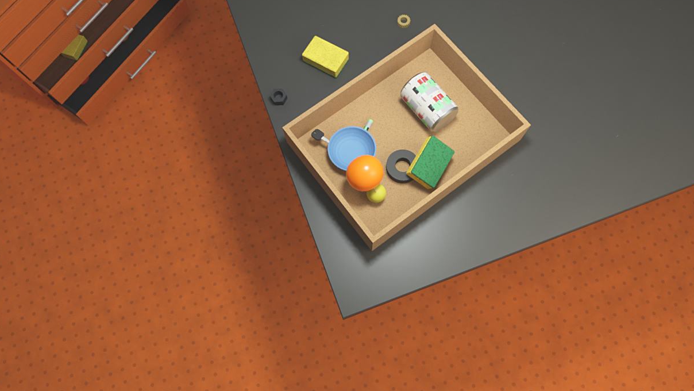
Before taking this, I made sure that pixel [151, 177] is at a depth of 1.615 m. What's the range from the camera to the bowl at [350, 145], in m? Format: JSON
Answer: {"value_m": 0.976}
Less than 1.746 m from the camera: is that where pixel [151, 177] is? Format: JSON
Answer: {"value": true}
